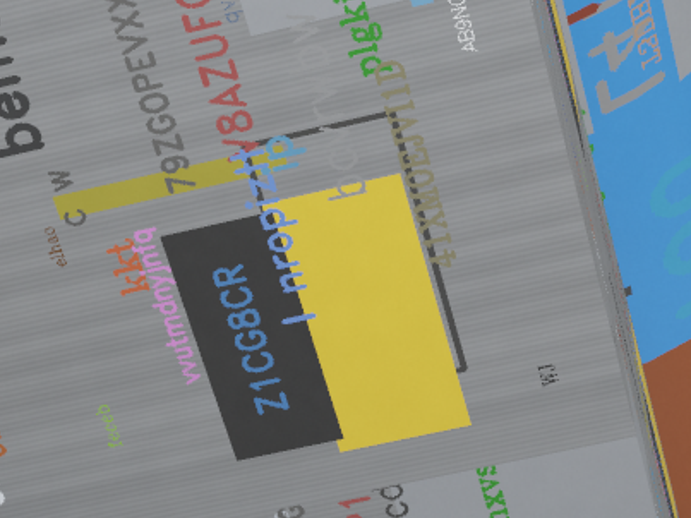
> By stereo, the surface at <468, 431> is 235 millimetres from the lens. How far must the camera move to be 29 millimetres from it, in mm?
206 millimetres
